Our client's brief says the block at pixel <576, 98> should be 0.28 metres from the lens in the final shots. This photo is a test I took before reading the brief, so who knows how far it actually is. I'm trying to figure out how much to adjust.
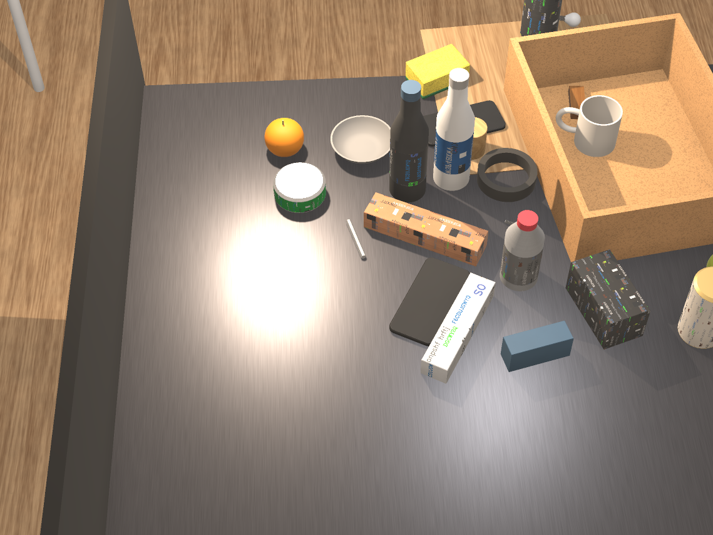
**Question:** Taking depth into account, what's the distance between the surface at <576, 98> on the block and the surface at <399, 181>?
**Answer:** 0.38 metres

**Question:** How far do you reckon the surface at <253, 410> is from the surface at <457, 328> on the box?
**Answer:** 0.32 metres

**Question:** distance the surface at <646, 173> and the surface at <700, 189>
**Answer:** 0.09 metres

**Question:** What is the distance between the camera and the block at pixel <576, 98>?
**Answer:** 2.12 metres

